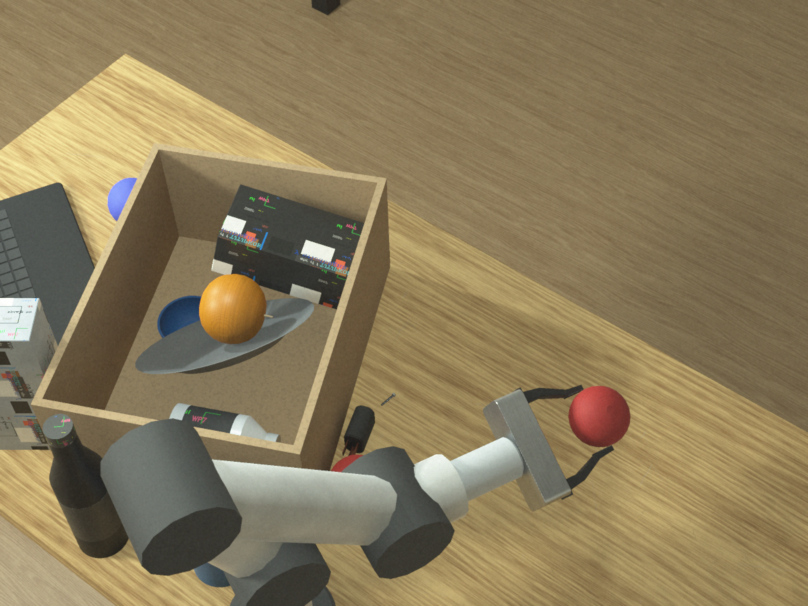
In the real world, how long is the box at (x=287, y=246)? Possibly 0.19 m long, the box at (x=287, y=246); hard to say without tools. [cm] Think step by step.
Distance ≈ 156.3 cm
Endpoints: (222, 226), (350, 266)
Span in pixels = √((350 - 222)² + (266 - 226)²) = 134 px
Focal length ≈ 1310 px
Actual span = distance · span in pixels / focal length = 156.3 · 134 / 1310 = 16.0 cm
